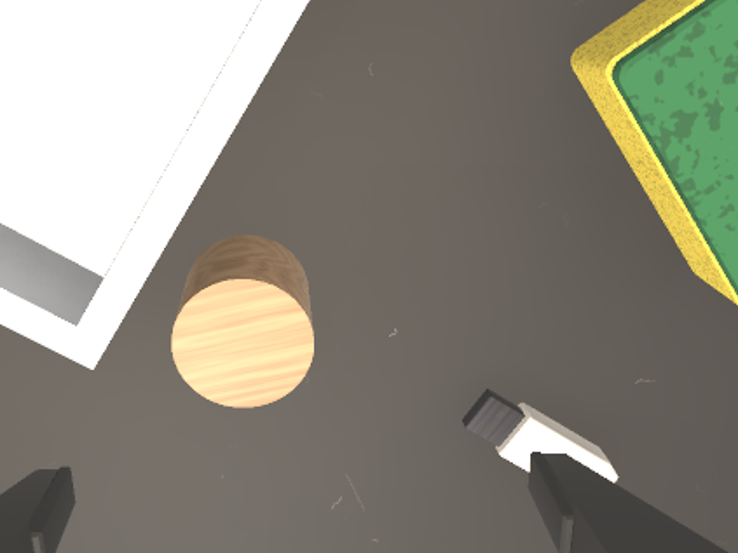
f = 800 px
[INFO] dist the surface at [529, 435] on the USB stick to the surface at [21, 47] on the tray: 16.4cm
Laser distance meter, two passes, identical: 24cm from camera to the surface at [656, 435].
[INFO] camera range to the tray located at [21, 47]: 17.8cm
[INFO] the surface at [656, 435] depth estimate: 24cm
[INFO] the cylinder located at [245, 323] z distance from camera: 17.9cm
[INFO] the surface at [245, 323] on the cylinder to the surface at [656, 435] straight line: 13.1cm
